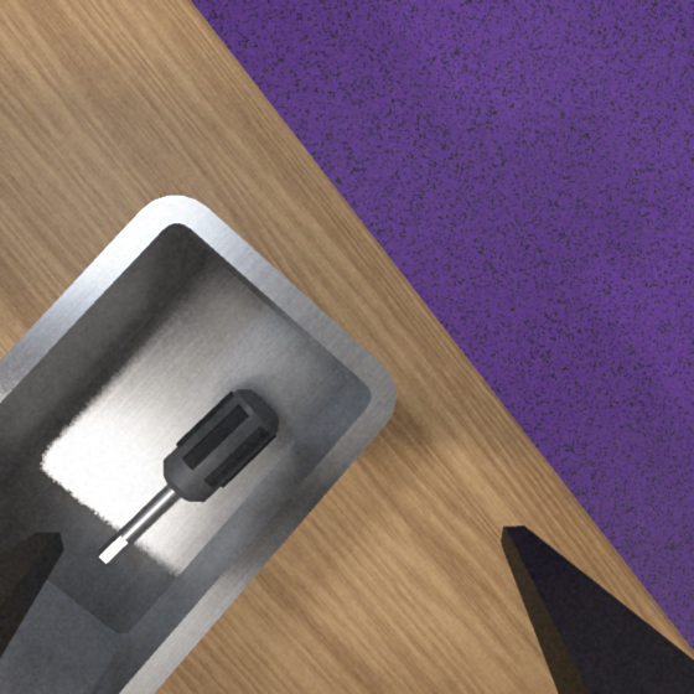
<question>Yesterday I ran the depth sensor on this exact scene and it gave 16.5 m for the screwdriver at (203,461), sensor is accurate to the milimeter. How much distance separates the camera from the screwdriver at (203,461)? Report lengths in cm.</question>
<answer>About 16.5 cm, going by the photo. Is 16.5 m a typo?</answer>
